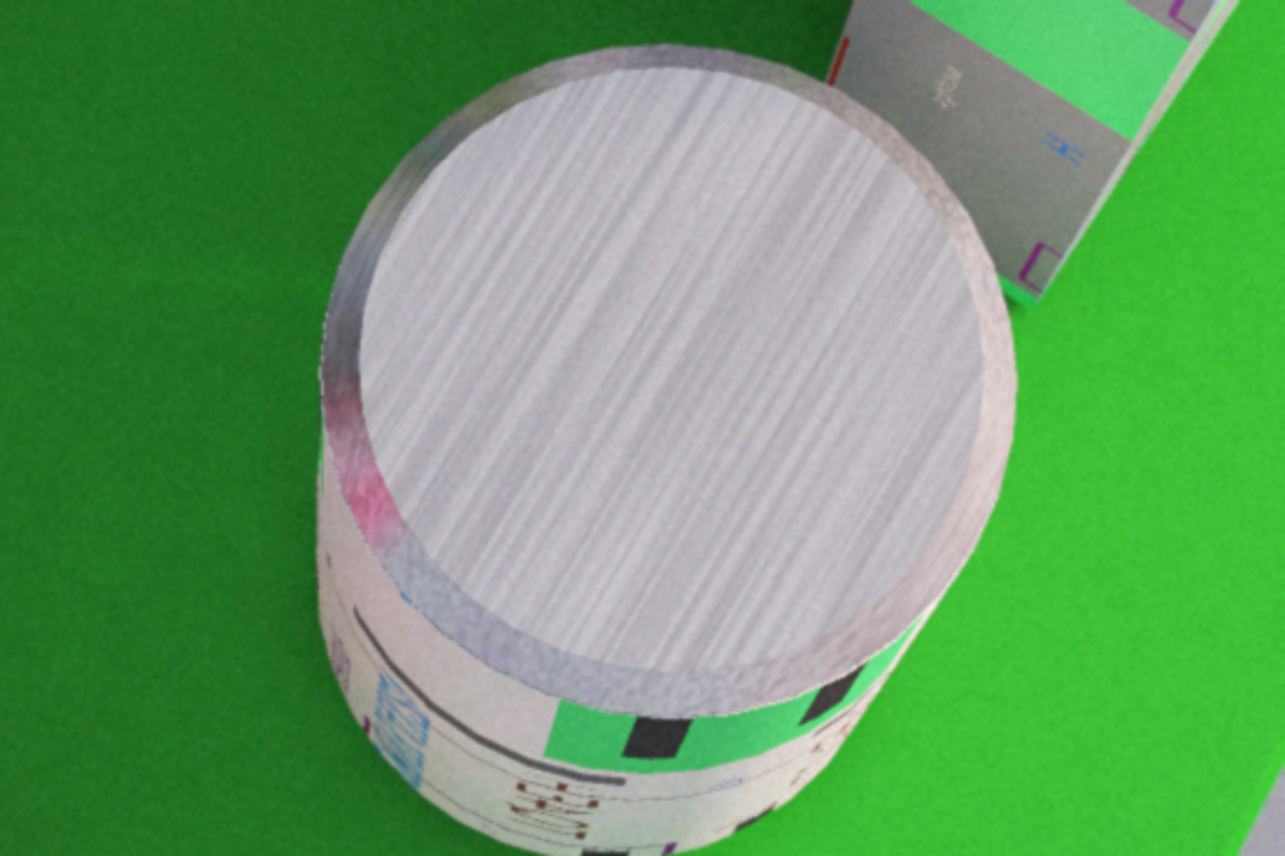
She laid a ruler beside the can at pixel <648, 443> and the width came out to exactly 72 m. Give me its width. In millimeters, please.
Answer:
It looks closer to 72 mm, so I'd double-check that 72 m.
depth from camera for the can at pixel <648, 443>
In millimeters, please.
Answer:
about 464 mm
